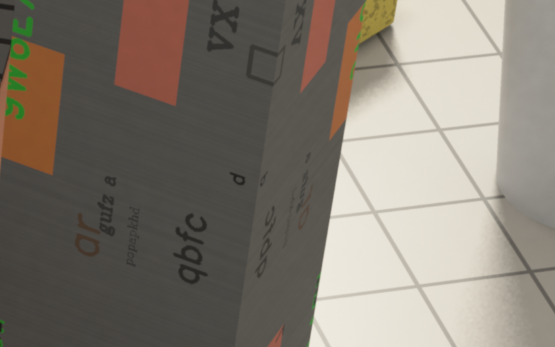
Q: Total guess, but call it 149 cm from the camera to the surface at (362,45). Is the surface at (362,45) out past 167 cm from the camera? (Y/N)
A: N.
